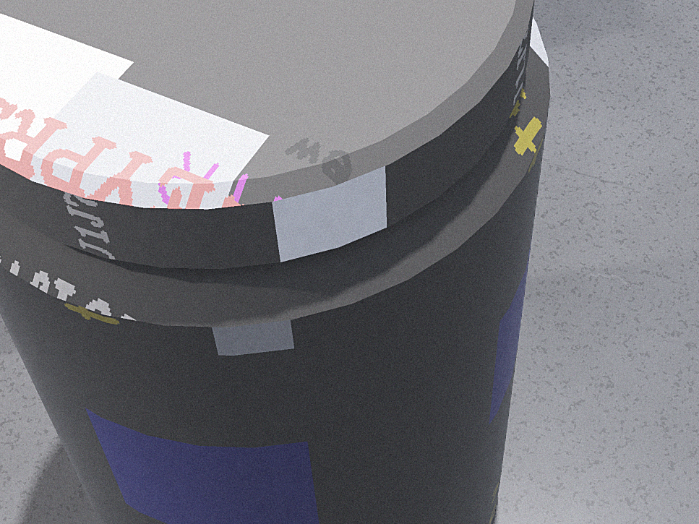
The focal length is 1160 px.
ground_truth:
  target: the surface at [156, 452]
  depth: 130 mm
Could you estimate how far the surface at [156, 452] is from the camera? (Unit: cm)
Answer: 13
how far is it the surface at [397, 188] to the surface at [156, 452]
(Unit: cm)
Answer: 4.6
